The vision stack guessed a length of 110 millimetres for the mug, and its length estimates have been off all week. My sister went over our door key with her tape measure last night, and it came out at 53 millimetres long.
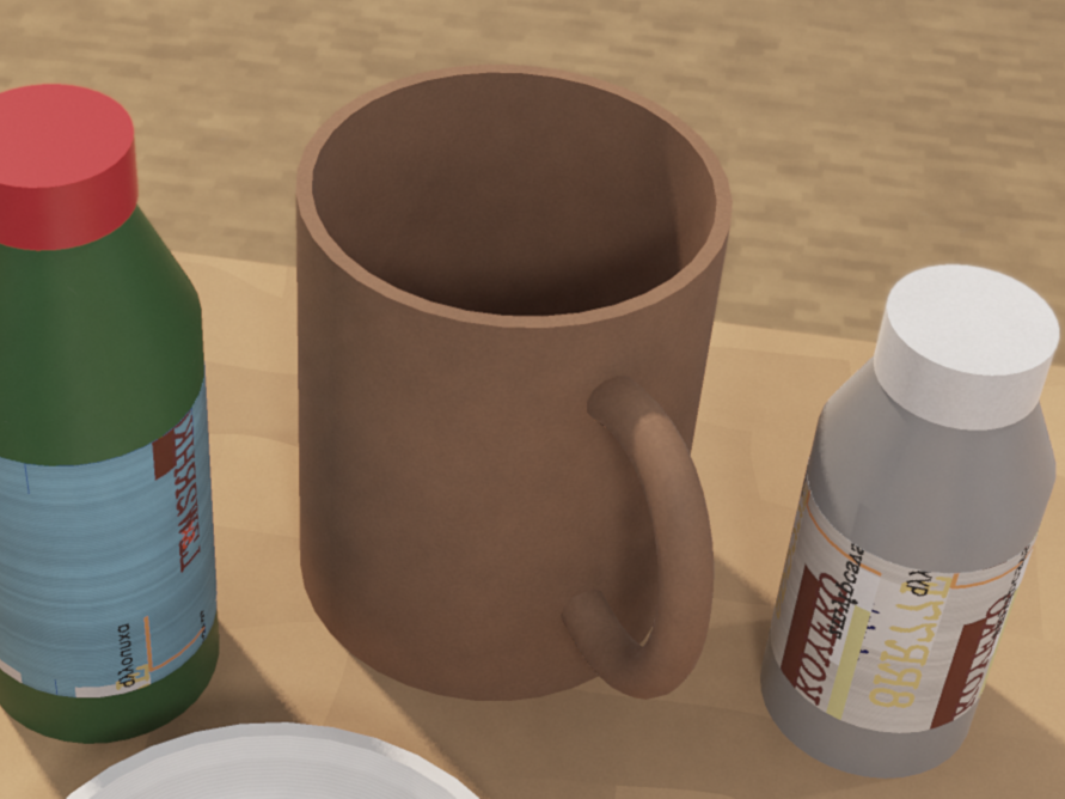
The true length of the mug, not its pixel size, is 131 millimetres.
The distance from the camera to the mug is 363 millimetres.
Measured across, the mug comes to 79 millimetres.
